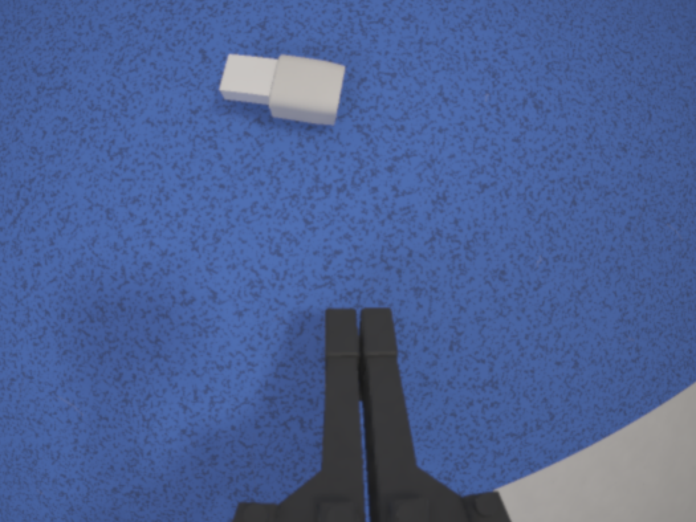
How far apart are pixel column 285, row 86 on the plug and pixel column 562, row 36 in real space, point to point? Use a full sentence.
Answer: As the crow flies, pixel column 285, row 86 on the plug to pixel column 562, row 36 is 4.5 inches.
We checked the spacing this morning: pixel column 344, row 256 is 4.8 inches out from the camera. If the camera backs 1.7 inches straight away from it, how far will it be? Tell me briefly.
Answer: That comes to 6.5 inches.
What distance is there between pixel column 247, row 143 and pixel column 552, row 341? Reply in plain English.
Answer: Straight-line distance, pixel column 247, row 143 to pixel column 552, row 341: 4.7 inches.
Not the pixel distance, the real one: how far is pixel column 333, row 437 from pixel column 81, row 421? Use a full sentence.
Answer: The segment joining pixel column 333, row 437 and pixel column 81, row 421 has a length of 4 inches.
